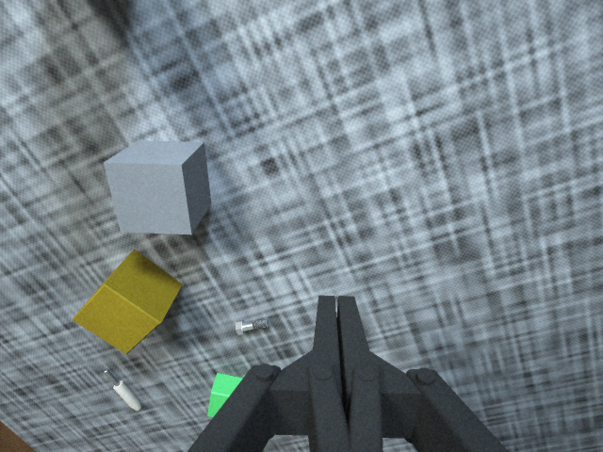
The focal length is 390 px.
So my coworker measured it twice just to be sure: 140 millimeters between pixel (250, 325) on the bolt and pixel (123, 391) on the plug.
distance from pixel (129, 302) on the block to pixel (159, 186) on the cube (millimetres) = 83
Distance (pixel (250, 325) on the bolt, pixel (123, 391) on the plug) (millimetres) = 140
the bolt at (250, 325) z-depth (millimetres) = 284
